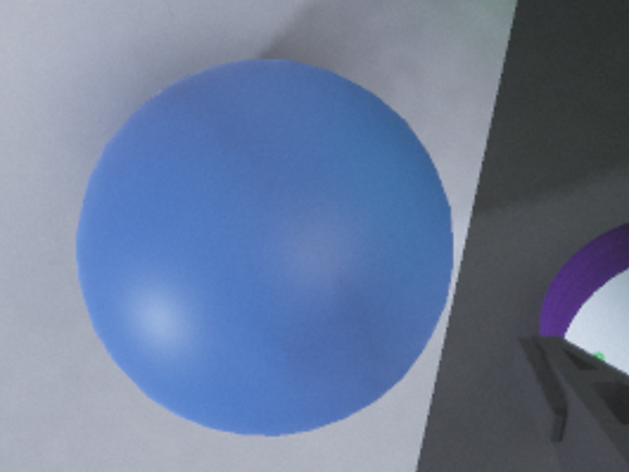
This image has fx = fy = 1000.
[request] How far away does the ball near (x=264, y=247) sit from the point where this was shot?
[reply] 145 mm
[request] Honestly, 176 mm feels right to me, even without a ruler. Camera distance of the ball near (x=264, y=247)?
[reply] 145 mm
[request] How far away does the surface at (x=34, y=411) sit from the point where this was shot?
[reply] 233 mm
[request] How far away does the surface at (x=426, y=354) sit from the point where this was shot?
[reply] 236 mm
